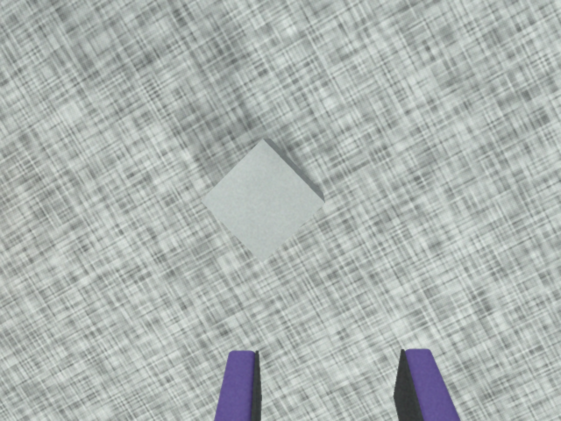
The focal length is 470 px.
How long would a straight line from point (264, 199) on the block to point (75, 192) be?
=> 10.5 cm.
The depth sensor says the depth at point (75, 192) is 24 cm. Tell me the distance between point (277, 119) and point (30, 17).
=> 12.9 cm.
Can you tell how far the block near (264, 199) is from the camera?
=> 19.7 cm.
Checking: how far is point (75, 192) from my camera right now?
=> 24 cm.
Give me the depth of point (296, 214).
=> 19.7 cm.
